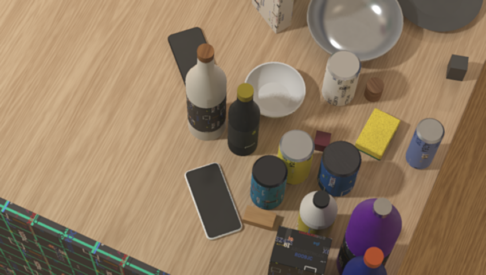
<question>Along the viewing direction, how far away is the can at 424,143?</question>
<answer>It's 6.6 ft away.</answer>
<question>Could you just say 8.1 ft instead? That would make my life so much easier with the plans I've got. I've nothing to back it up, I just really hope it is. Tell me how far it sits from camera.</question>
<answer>6.6 ft, roughly.</answer>
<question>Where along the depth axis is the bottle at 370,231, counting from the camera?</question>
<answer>Around 5.9 ft.</answer>
